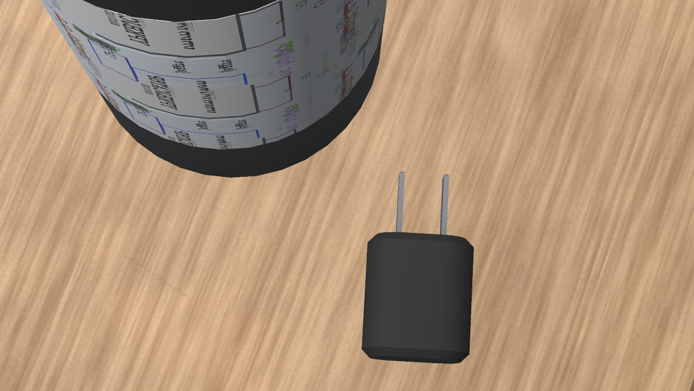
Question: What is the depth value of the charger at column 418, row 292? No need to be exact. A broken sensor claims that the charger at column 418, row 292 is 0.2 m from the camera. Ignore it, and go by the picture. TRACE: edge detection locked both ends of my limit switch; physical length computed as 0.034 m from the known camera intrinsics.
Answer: 0.4 m

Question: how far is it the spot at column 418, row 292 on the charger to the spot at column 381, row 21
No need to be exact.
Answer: 0.08 m

